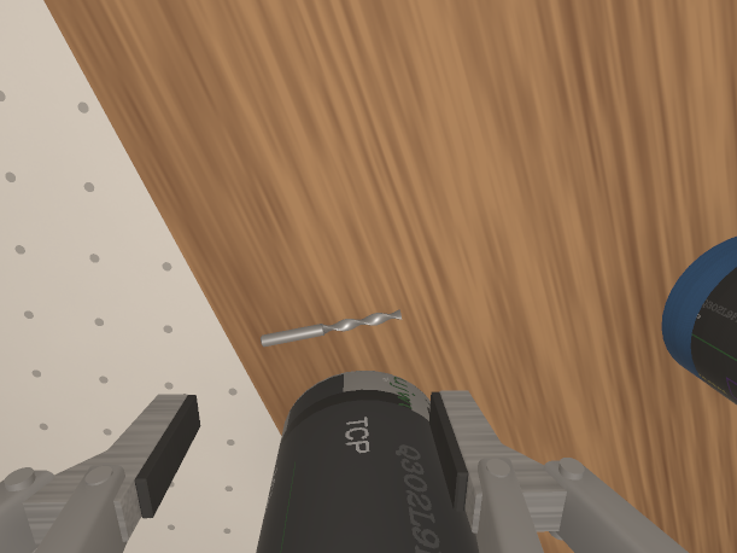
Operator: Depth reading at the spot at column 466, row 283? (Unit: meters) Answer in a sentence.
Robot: The spot at column 466, row 283 sits about 0.157 meters away.
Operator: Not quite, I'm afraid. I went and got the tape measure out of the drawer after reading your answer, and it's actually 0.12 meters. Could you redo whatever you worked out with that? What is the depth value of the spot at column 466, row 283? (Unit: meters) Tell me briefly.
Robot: 0.12 meters from the camera.
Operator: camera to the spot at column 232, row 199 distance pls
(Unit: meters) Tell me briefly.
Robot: 0.109 meters.
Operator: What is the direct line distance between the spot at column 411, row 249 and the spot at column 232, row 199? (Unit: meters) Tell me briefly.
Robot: 0.05 meters
